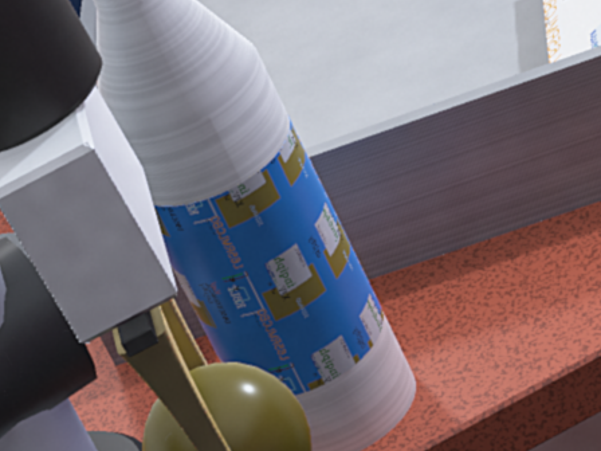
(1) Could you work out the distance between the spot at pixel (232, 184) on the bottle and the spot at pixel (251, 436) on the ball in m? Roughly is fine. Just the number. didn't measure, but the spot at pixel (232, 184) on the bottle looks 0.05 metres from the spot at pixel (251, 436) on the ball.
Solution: 0.39
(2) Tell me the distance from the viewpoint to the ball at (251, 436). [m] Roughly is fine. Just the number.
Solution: 1.21
